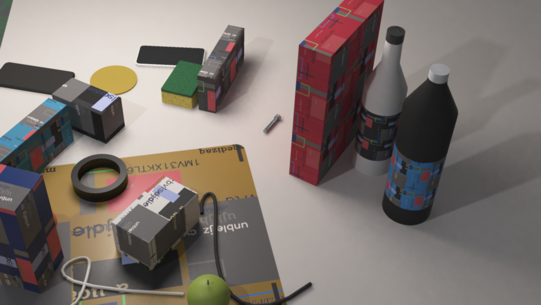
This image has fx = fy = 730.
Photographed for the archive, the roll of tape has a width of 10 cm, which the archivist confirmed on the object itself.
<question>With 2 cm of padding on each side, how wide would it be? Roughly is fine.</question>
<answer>14 cm.</answer>
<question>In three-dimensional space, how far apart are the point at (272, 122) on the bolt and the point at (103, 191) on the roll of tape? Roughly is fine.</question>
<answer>37 cm.</answer>
